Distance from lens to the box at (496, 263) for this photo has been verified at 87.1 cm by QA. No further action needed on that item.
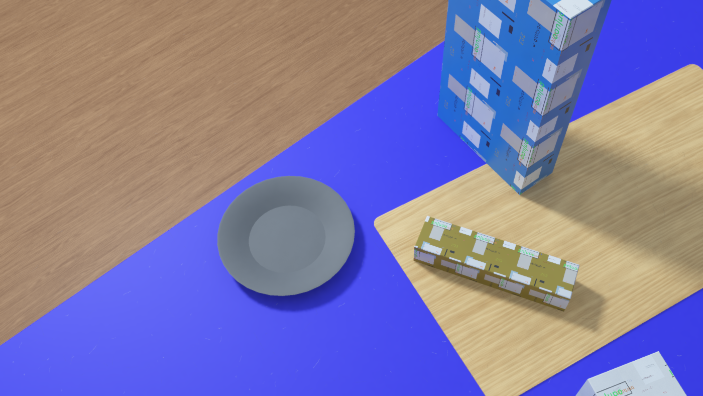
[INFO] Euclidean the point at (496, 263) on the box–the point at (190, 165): 132.9 cm
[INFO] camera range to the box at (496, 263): 87.1 cm
